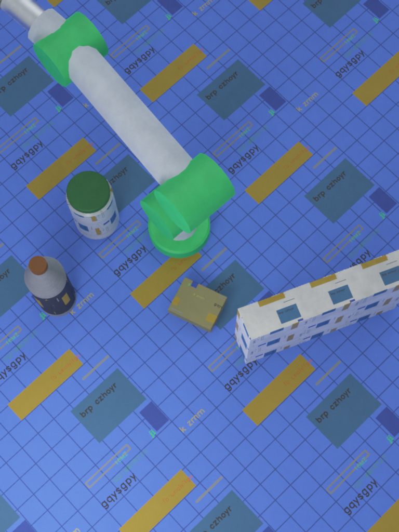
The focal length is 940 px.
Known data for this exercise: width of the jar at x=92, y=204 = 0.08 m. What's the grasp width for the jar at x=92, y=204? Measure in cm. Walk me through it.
True span ≈ 8.0 cm, as given
There's nothing to calculate: the width is 8.0 cm.
